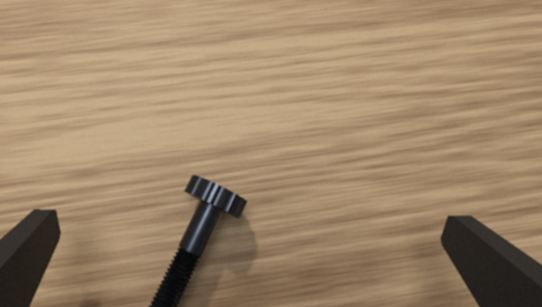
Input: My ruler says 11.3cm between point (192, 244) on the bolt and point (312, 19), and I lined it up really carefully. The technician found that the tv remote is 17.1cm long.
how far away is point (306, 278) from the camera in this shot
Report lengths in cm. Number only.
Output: 15.4
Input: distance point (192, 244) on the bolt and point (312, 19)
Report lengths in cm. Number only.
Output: 11.3
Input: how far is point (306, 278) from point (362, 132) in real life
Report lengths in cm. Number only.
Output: 6.5
